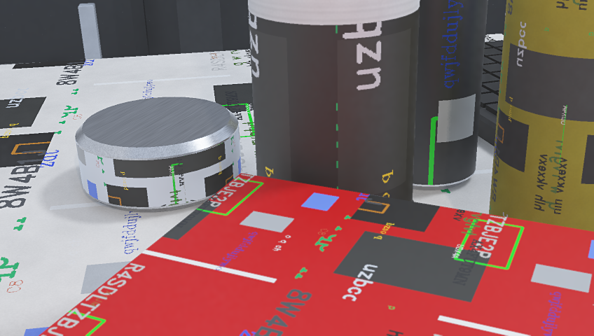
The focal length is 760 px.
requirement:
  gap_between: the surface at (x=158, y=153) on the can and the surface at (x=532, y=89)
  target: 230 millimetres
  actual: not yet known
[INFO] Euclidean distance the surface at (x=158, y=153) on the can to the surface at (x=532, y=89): 176 millimetres.
